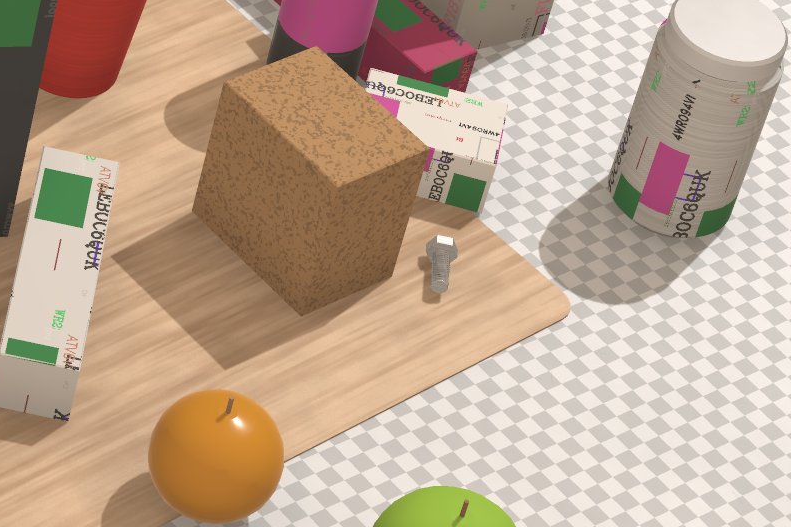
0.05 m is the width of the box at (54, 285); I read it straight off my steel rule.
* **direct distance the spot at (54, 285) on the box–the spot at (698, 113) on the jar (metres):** 0.46
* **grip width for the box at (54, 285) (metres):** 0.05
